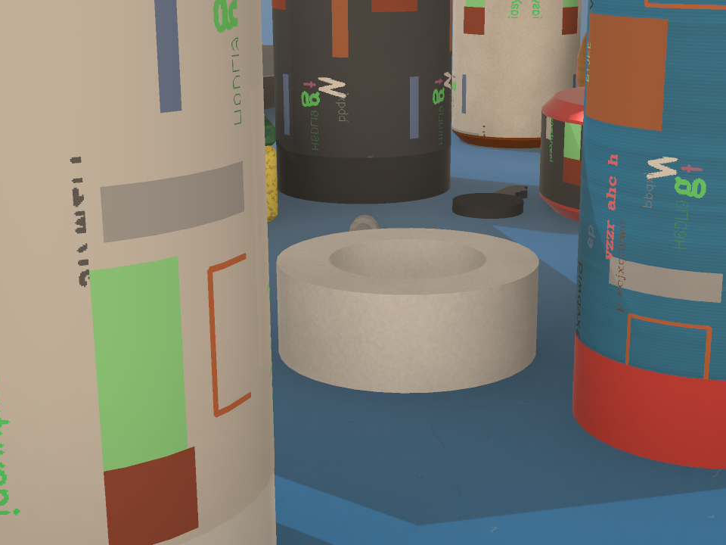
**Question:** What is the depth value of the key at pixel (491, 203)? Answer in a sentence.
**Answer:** The scene depth at the key at pixel (491, 203) is 0.365 m.

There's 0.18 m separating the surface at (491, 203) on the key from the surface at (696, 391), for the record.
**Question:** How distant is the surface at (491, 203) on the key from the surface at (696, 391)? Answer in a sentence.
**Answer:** The Euclidean distance from the surface at (491, 203) on the key to the surface at (696, 391) measures 0.18 m.

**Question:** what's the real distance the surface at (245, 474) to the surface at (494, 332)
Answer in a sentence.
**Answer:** The direct distance between the surface at (245, 474) and the surface at (494, 332) works out to 0.088 m.

